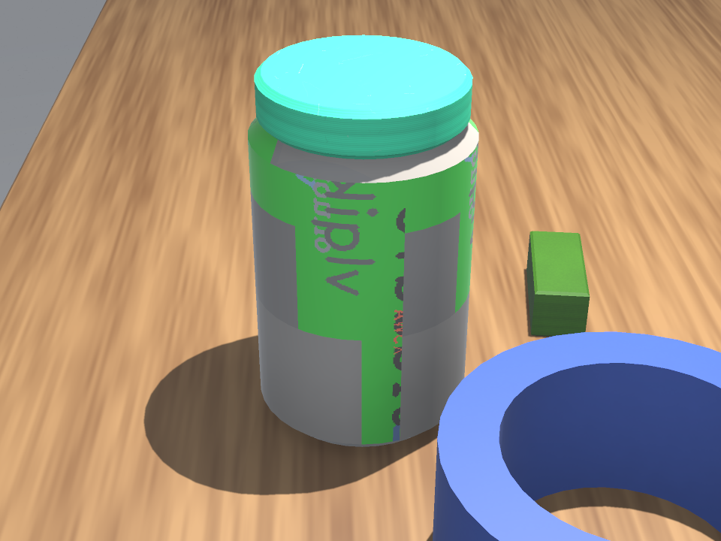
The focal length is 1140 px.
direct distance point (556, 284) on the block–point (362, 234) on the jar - 5 inches
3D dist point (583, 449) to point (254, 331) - 6 inches
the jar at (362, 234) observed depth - 13 inches
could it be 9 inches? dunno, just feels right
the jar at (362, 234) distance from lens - 13 inches
